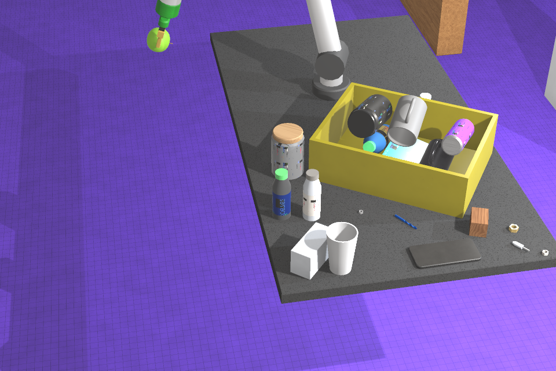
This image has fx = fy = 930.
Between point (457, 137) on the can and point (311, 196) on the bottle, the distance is 0.39 m.
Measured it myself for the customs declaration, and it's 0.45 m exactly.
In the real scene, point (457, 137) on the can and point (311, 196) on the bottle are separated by 0.45 m, point to point.
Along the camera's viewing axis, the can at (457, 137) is 2.6 m out.
